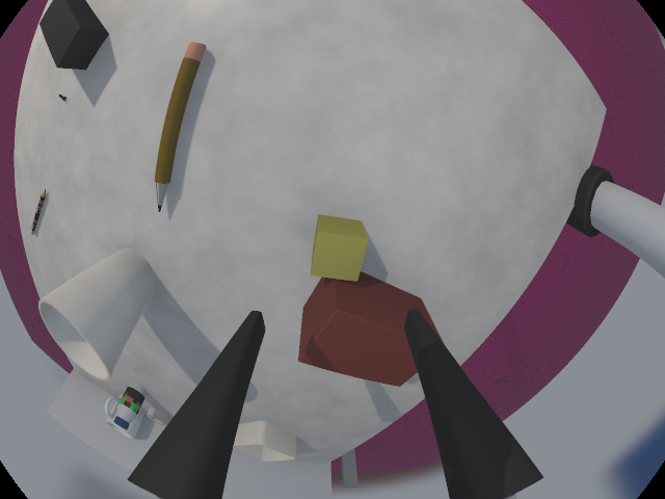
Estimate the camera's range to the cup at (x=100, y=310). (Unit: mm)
123 mm
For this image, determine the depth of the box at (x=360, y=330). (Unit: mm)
155 mm
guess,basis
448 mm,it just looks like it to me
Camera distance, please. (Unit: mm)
155 mm
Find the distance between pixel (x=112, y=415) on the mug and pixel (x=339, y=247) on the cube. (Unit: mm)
636 mm
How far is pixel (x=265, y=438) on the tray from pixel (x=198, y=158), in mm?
425 mm
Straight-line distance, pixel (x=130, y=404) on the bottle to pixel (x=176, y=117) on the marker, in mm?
480 mm
